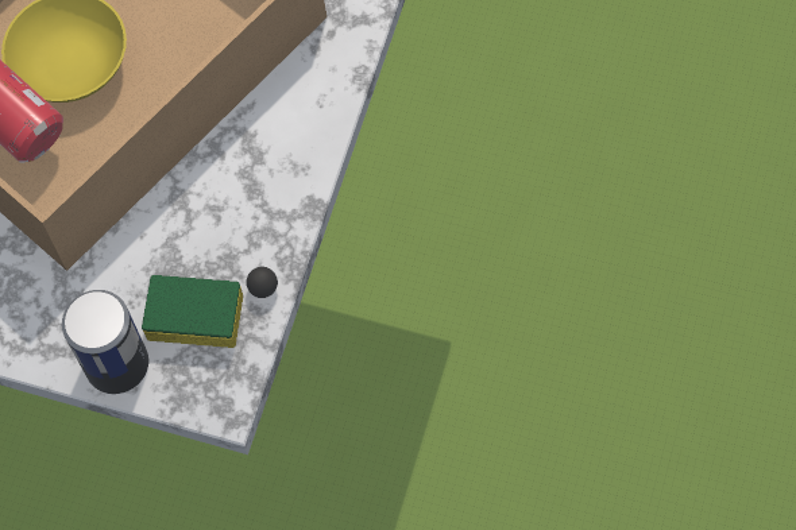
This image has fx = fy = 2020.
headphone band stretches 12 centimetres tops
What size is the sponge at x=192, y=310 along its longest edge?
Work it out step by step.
Distance: about 204.0 cm
Endpoints: (146, 307), (239, 315)
Apparent size = sqrt((239 - 146)^2 + (315 - 307)^2) = 93 px
Physical size = distance * apparent size / focal length = 204.0 * 93 / 2020 = 9.4 cm
